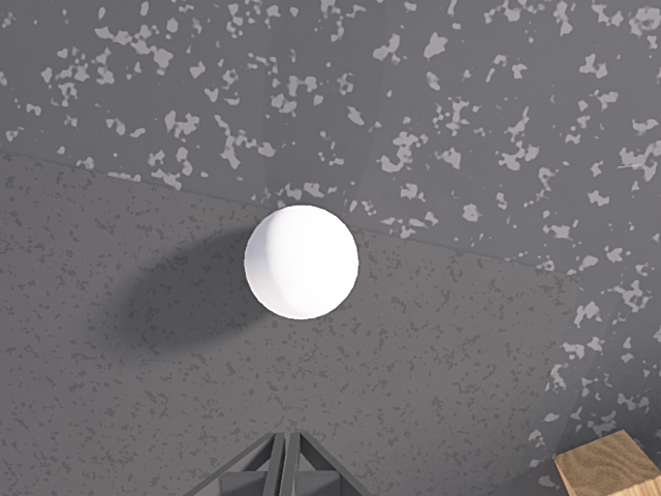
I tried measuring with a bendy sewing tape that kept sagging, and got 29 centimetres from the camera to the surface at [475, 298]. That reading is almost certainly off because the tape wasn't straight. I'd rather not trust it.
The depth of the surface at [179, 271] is 23 centimetres.
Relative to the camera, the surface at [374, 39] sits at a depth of 21 centimetres.
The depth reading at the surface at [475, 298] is 23 centimetres.
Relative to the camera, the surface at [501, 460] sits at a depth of 25 centimetres.
